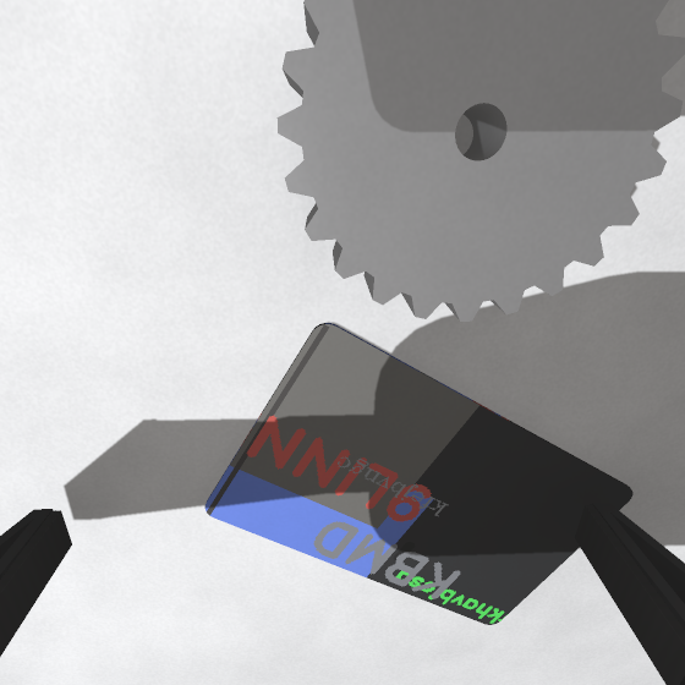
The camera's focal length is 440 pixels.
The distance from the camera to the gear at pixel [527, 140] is 5.9 cm.
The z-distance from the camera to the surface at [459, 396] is 9 cm.
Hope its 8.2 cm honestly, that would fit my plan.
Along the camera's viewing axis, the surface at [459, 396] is 9 cm out.
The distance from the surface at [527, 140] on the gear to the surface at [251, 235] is 4.5 cm.
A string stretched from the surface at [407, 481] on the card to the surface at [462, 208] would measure 6.2 cm.
